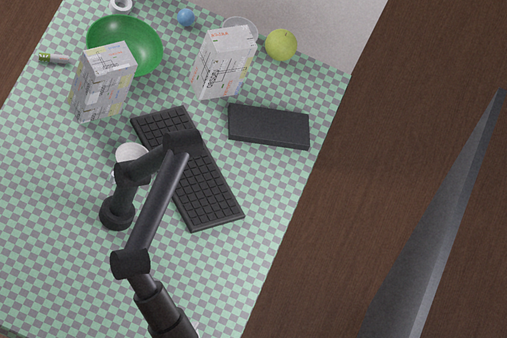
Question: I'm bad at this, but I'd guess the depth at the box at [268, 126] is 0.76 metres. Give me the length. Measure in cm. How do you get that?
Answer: Distance from the camera ≈ 447.5 cm
Edge pixels: (227, 120), (309, 132)
Apparent size = √((309 − 227)² + (132 − 120)²) = 83 px
Focal length ≈ 2060 px
Physical size = distance from the camera × apparent size / focal length = 447.5 × 83 / 2060 = 18.0 cm
